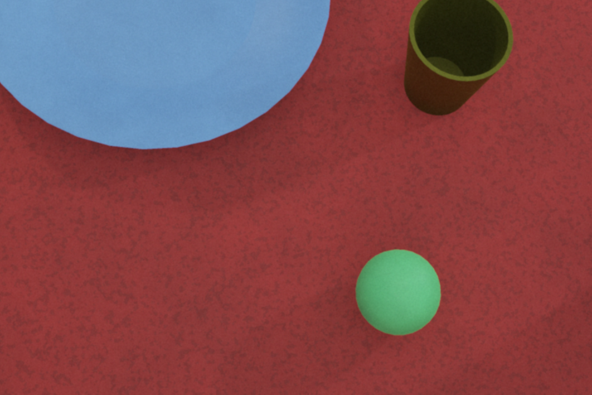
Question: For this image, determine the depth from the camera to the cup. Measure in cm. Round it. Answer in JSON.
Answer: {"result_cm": 64}

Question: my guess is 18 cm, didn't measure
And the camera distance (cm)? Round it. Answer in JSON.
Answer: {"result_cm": 64}

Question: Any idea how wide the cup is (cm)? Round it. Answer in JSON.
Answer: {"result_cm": 9}

